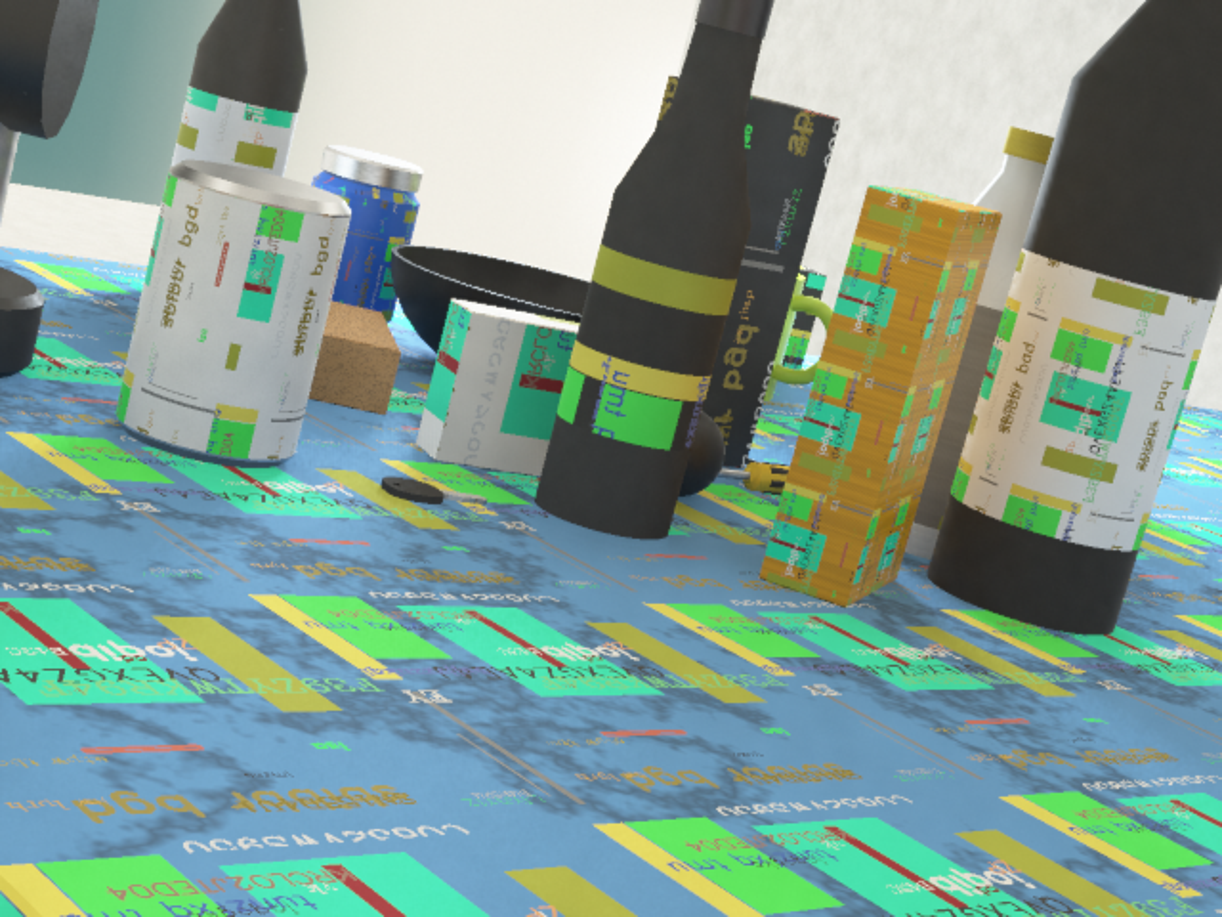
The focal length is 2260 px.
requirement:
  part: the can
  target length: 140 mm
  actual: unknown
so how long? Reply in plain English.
Around 121 mm long.

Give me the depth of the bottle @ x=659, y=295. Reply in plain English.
Roughly 933 mm from the viewpoint.

